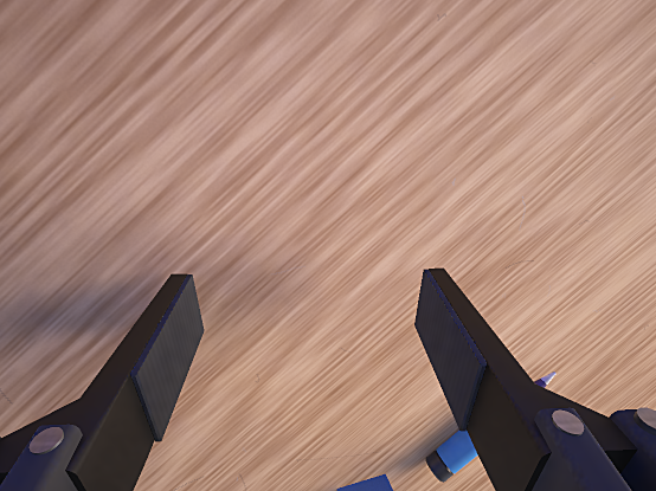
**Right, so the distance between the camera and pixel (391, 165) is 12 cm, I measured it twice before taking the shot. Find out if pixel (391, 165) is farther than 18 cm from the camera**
No

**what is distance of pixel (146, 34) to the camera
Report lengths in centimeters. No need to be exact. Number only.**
9

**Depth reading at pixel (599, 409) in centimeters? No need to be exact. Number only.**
23

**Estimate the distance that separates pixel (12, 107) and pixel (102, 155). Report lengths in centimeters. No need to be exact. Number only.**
2

